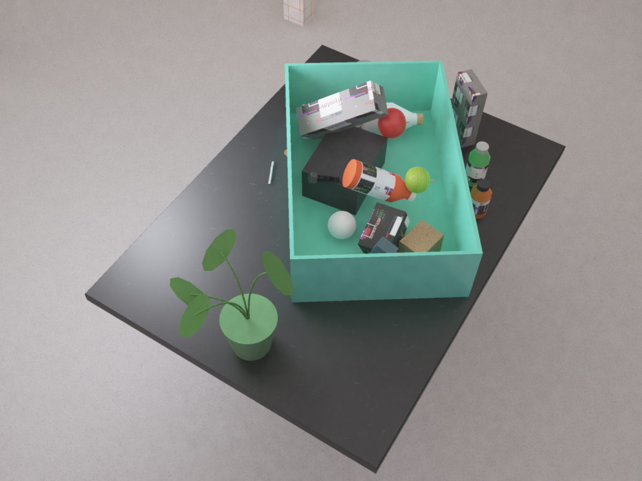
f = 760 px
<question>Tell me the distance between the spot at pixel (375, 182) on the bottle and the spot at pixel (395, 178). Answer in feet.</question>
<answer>0.2 feet</answer>
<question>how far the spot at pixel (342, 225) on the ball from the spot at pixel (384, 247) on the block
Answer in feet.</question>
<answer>0.4 feet</answer>
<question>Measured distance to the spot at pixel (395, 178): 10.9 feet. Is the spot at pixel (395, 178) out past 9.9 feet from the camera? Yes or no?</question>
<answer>Yes</answer>
